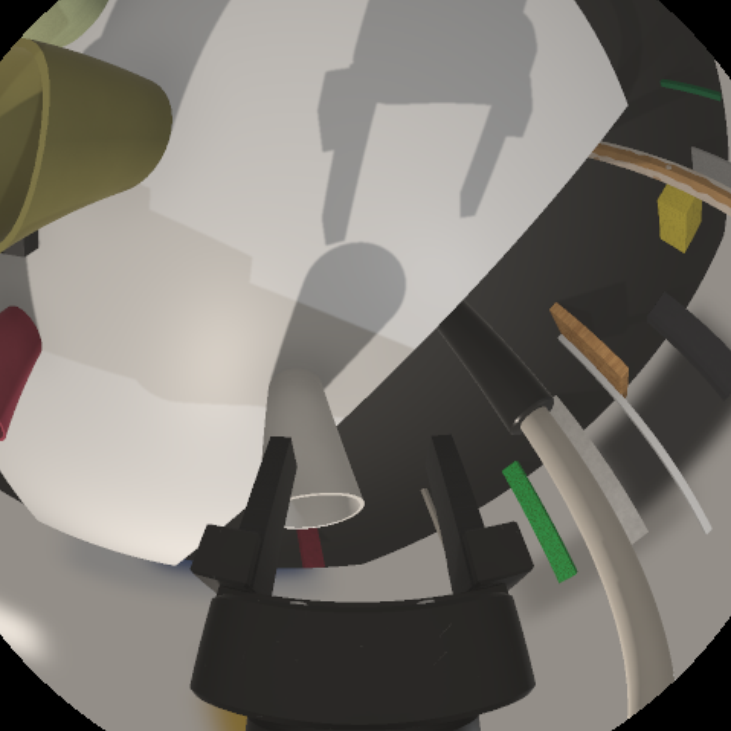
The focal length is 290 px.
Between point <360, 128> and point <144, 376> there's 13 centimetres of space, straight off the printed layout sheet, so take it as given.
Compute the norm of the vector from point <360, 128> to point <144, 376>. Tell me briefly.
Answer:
Straight line: 13 centimetres.
